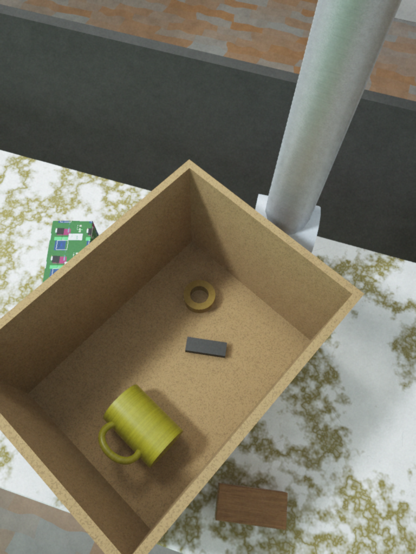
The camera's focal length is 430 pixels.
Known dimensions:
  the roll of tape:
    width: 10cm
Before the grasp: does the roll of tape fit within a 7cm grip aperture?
No.

